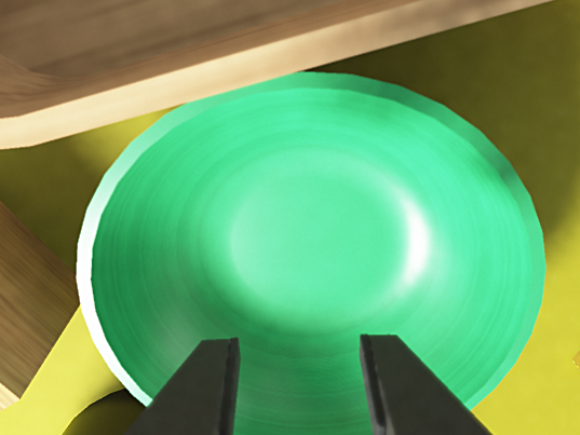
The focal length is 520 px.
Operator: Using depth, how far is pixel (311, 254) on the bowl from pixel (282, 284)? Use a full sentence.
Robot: In the real scene, pixel (311, 254) on the bowl and pixel (282, 284) are separated by 13 mm, point to point.
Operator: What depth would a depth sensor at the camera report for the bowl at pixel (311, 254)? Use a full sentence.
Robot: The range from the camera to the bowl at pixel (311, 254) is 150 mm.
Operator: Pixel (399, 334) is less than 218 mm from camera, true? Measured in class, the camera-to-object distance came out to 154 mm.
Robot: Yes
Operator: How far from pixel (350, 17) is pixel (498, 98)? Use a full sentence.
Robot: Pixel (498, 98) and pixel (350, 17) are 61 mm apart.
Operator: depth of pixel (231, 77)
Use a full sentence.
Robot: The distance between the lens and pixel (231, 77) is 91 mm.
